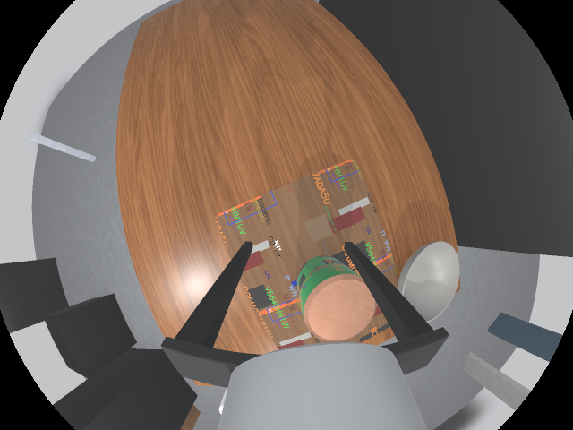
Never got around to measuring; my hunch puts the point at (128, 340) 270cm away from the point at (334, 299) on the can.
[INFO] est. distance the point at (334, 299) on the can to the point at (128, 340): 187.3cm
